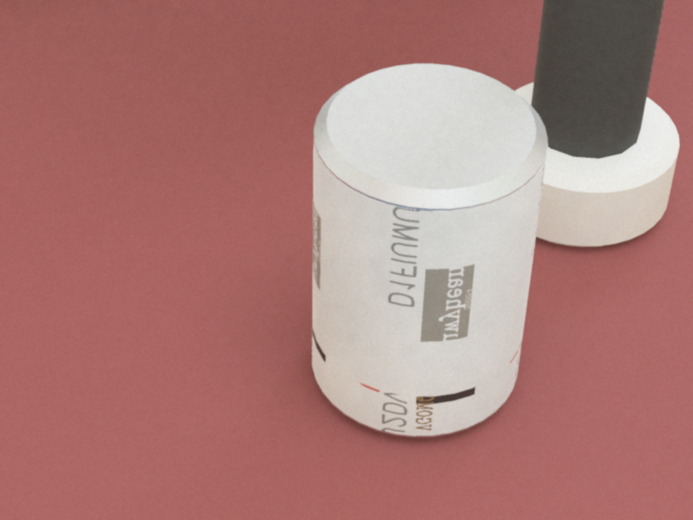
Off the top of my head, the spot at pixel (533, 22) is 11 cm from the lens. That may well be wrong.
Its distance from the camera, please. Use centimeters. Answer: About 73.3 cm.
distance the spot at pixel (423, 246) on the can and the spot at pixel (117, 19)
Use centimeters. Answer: About 30.7 cm, straight-line.
